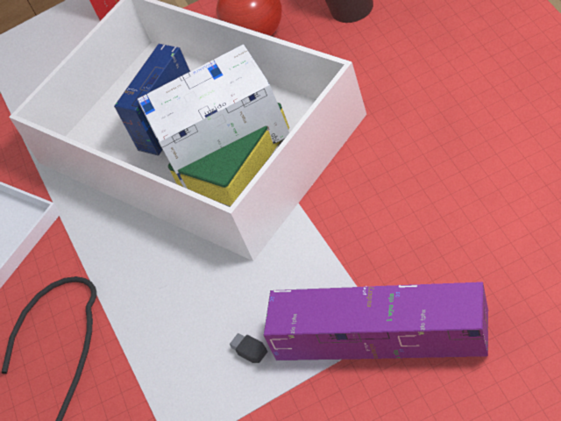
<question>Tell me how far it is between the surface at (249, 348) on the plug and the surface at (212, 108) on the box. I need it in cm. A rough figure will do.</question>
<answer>About 24 cm apart.</answer>
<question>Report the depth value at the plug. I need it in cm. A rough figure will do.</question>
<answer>Estimated at 96 cm.</answer>
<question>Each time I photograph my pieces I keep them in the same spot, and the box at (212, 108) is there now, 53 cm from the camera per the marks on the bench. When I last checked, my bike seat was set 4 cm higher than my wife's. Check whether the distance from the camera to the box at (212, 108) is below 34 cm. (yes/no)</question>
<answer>no</answer>
